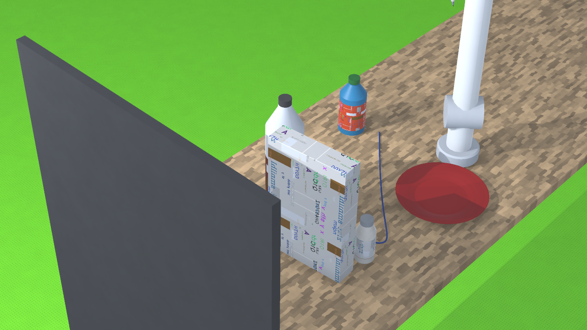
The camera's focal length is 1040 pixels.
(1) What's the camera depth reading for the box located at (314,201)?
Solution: 2.18 m
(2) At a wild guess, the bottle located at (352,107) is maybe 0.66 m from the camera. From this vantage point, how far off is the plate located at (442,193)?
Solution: 2.5 m
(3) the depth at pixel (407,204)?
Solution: 2.45 m
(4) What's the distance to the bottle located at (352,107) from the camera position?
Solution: 2.62 m
